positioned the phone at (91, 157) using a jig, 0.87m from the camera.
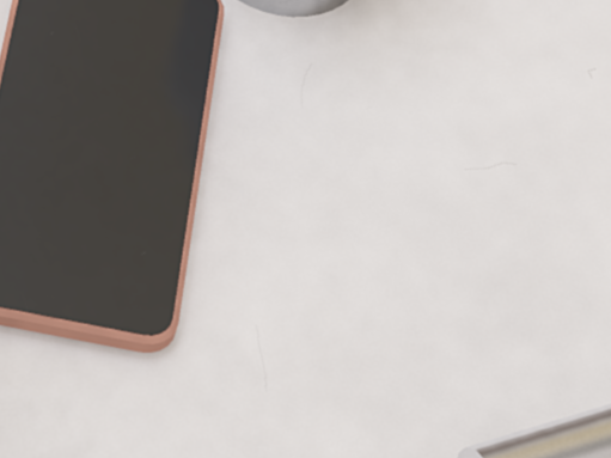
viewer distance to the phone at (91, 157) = 0.87m
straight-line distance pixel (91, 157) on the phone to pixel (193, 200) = 0.04m
